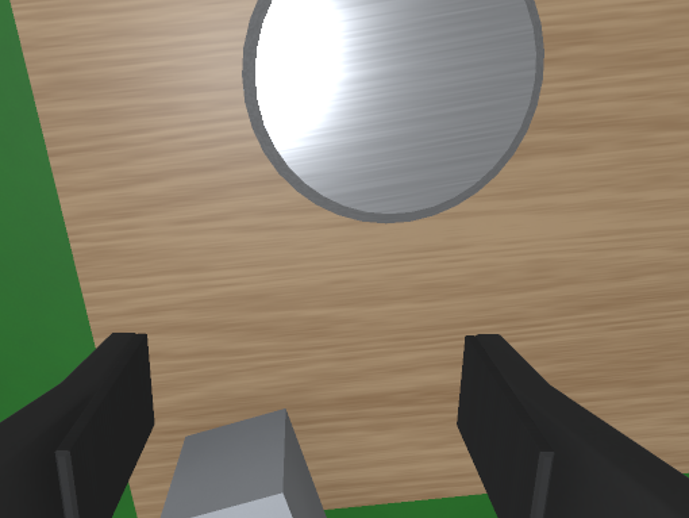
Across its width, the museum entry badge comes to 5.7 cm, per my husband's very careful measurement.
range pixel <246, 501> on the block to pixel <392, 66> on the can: 14.2 cm
